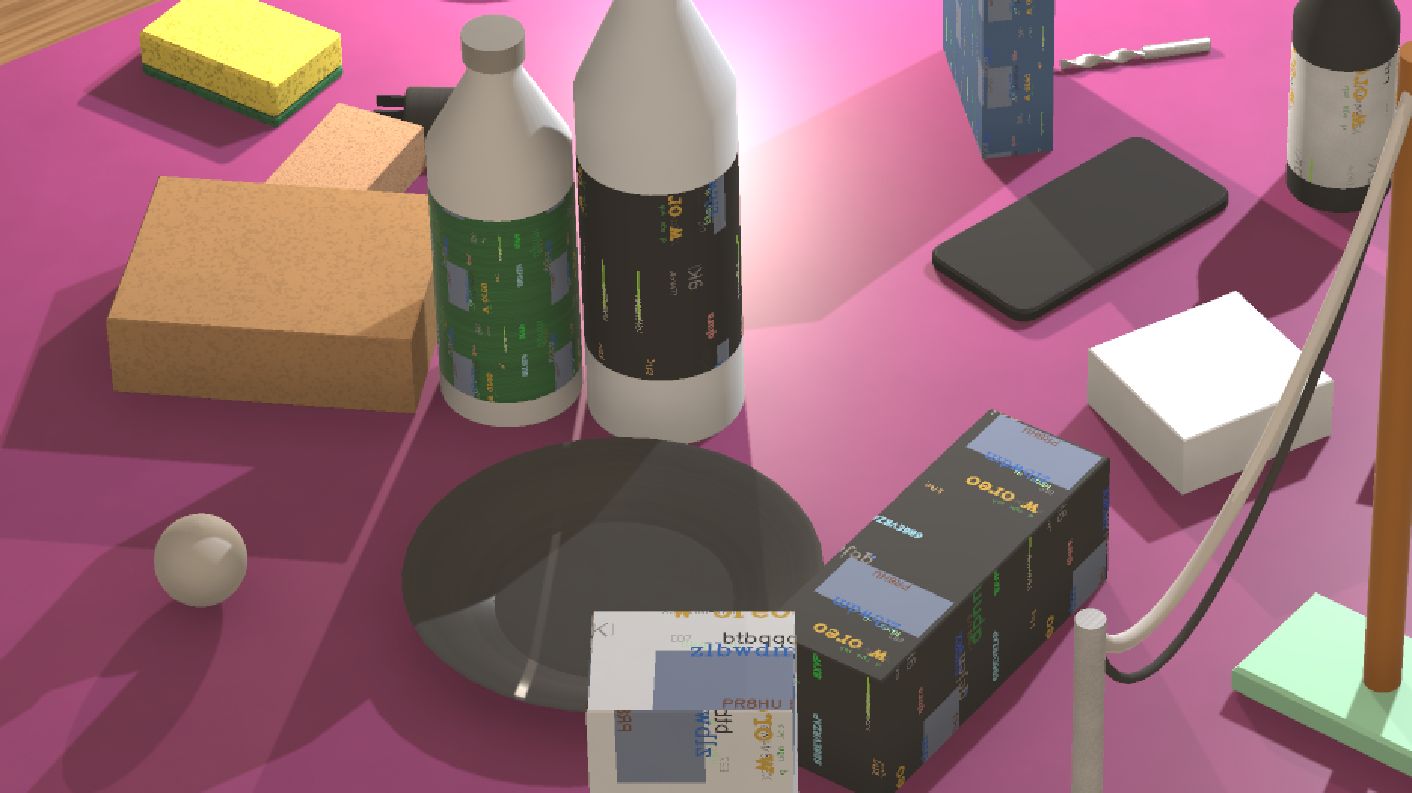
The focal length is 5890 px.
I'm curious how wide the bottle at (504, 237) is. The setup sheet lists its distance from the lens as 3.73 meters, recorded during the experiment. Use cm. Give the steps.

Depth ≈ 373.0 cm, as given
Edges: (431, 224), (575, 216)
Apparent size = sqrt((575 - 431)^2 + (224 - 216)^2) = 144 px
Actual size = depth * apparent size / focal length = 373.0 * 144 / 5890 = 9.1 cm
